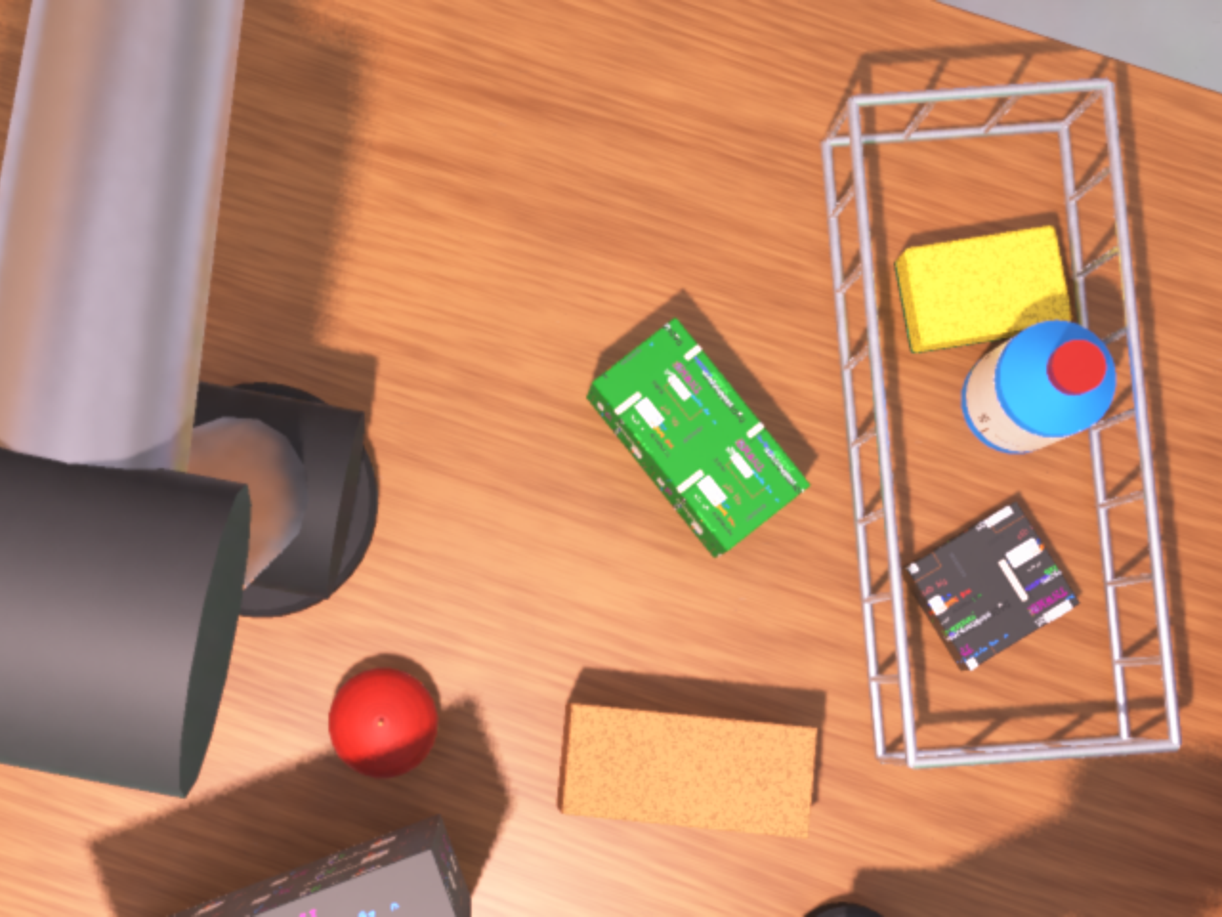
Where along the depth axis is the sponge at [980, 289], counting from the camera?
About 1.32 m.
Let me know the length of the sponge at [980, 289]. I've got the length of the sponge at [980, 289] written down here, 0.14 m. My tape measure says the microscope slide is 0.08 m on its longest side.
Based on your figure, 0.14 m.
